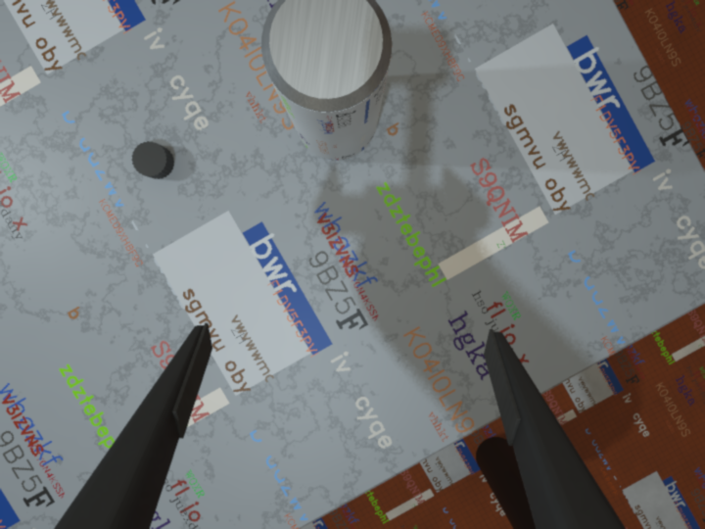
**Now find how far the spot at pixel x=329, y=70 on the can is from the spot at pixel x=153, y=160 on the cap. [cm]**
16.8

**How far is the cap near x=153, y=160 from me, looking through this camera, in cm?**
32.5

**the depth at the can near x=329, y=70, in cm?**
20.5

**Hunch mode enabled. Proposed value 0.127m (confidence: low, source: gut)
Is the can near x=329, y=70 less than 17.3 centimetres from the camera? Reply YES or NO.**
NO

